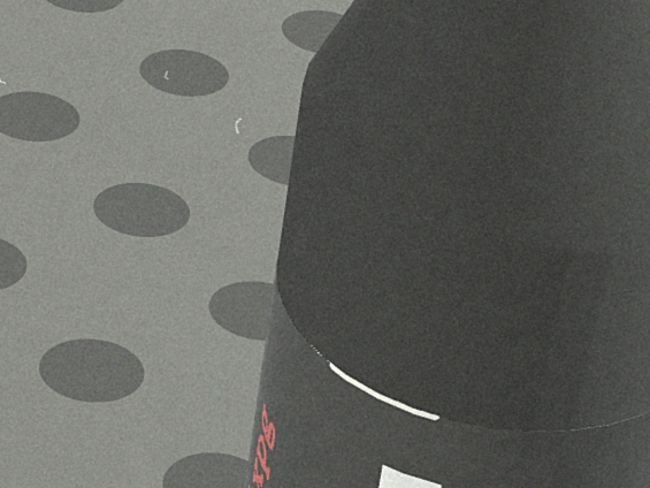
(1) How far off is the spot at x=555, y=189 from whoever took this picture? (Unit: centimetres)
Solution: 44.3
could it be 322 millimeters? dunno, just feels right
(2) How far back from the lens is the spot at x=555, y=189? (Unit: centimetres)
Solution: 44.3
